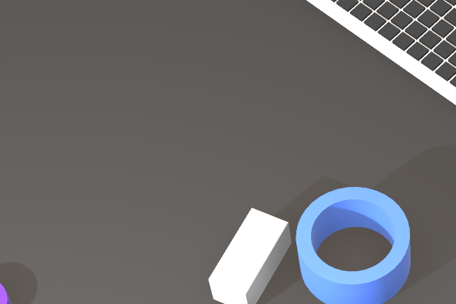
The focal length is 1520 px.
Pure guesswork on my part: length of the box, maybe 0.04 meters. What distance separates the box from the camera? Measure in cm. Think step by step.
Actual size ≈ 9.1 cm
Endpoints: (225, 303), (275, 217)
Size in pixels = √((275 - 225)² + (303 - 217)²) = 99 px
Distance from the camera = focal length · actual size / size in pixels = 1520 · 9.1 / 99 = 139.7 cm
